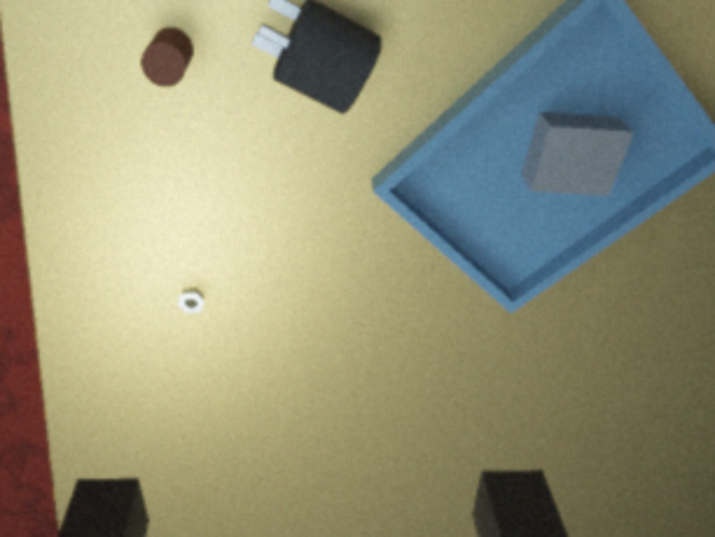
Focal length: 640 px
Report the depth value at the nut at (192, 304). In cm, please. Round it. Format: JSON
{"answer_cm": 46}

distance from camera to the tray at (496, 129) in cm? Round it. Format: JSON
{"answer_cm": 40}

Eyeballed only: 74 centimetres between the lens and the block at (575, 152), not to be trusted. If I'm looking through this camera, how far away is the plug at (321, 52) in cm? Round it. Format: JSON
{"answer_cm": 33}

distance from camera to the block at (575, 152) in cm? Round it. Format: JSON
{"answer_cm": 39}

